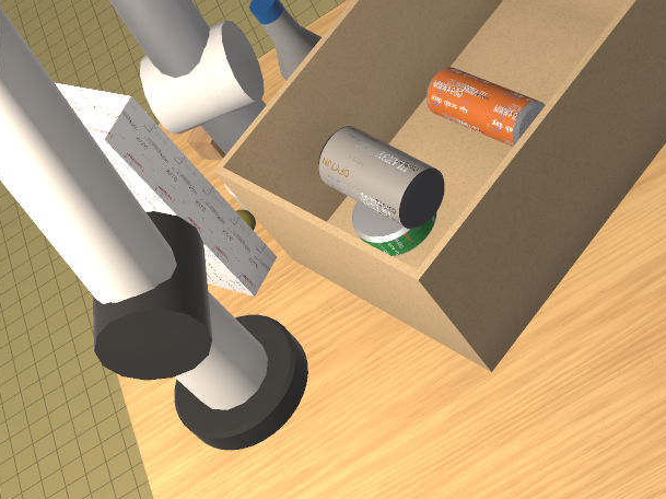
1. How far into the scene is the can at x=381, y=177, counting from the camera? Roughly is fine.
About 154 centimetres.
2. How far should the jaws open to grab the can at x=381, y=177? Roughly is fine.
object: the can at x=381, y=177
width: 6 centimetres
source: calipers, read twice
6 centimetres.
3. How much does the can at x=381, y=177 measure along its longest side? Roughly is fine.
About 13 centimetres.
